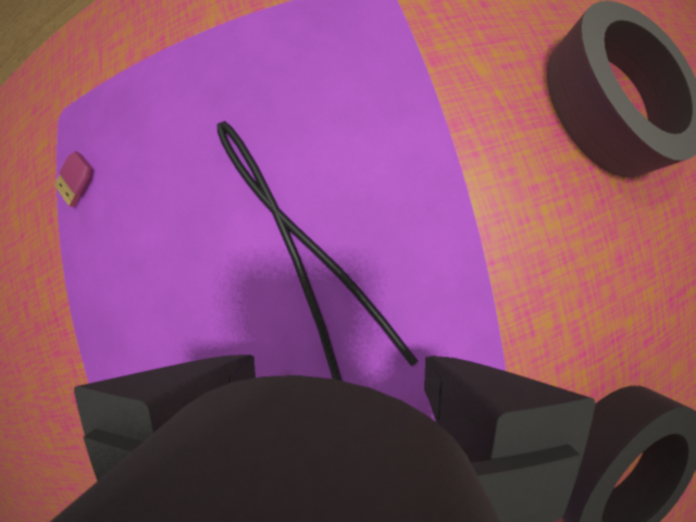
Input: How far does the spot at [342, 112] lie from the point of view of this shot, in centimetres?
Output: 18cm
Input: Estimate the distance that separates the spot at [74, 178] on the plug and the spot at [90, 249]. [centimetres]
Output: 5.2cm
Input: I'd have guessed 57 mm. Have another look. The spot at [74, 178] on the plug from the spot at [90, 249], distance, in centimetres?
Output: 5.2cm
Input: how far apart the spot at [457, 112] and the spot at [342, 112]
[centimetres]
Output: 6.6cm
